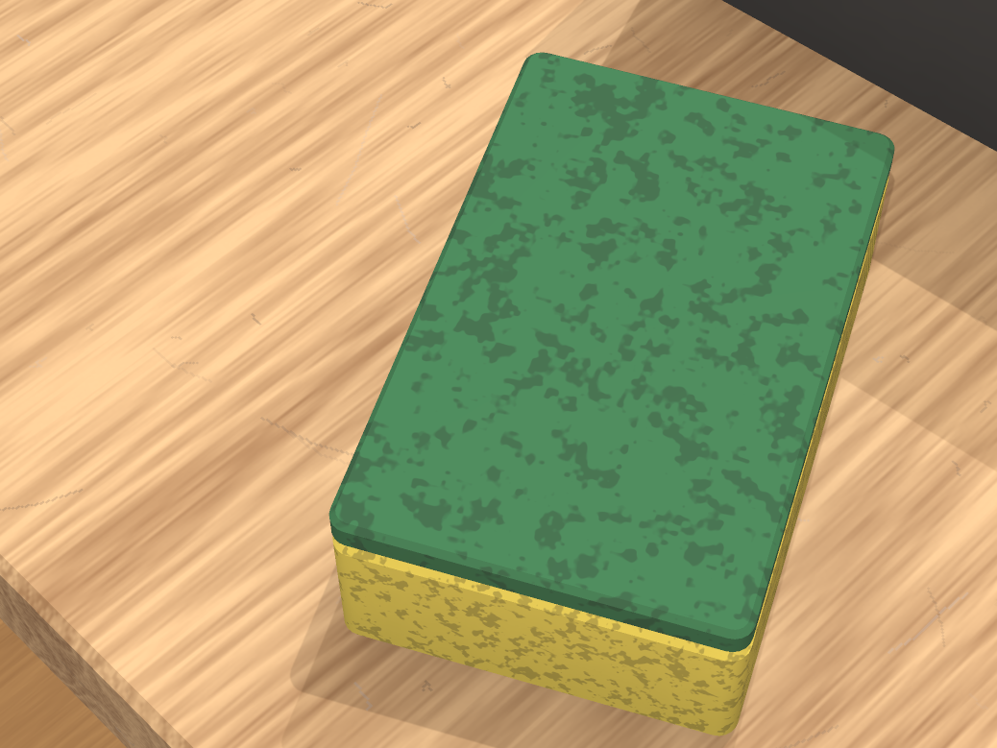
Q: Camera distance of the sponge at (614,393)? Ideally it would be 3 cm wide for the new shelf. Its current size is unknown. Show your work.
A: Actual size ≈ 6.6 cm
Opposite edges: (411, 323), (818, 441)
Size in the image = √((818 − 411)² + (441 − 323)²) = 424 px
Focal length ≈ 2190 px
Distance = focal length × actual size / size in the image = 2190 × 6.6 / 424 = 34.1 cm
